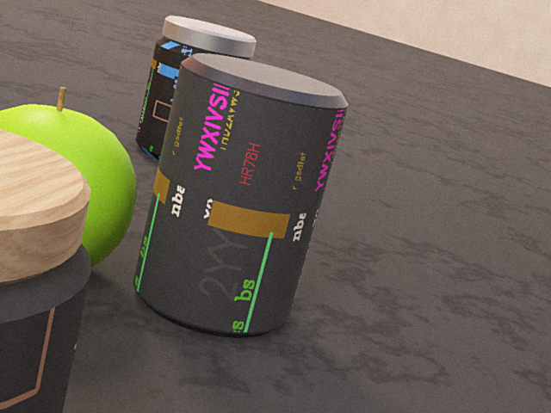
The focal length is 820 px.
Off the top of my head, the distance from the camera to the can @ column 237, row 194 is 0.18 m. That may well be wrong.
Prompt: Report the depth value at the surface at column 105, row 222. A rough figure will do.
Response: 0.34 m

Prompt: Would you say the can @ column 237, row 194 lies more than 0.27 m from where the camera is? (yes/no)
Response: yes

